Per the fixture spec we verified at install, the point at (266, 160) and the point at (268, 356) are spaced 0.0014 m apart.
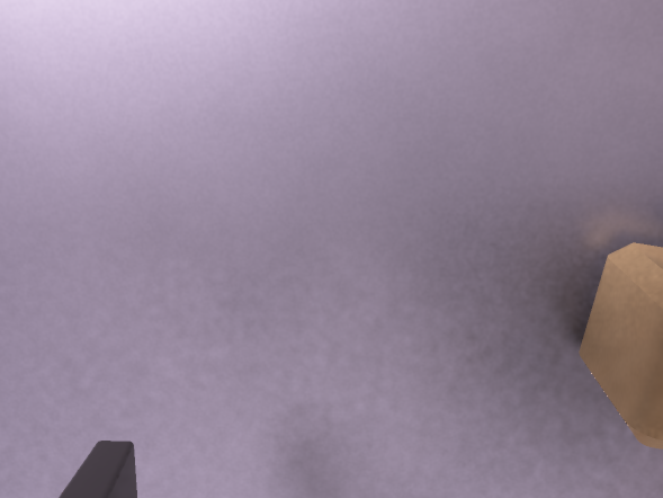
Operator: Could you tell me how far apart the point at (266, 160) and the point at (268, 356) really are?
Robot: 0.0014 m can't be right. It looks like about 0.035 m.
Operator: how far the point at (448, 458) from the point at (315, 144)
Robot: 0.063 m.
